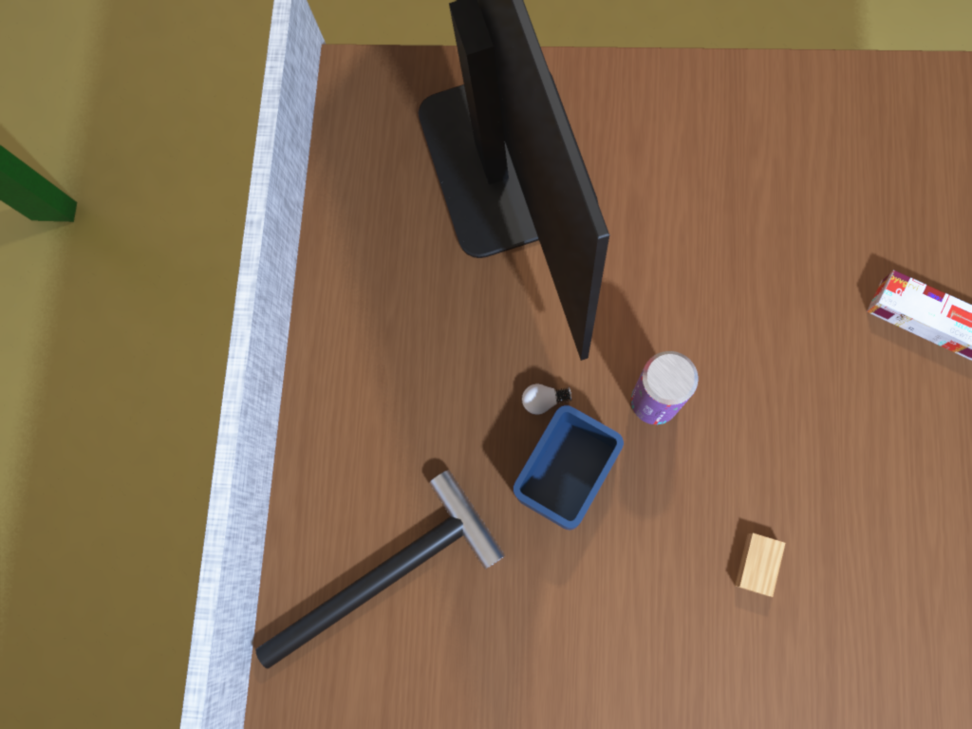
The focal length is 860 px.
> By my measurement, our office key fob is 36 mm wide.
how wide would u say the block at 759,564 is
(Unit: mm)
The block at 759,564 measures 38 mm across.
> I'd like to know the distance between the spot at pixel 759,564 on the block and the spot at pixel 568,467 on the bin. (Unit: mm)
Measured point to point, the spot at pixel 759,564 on the block and the spot at pixel 568,467 on the bin are 221 mm apart.
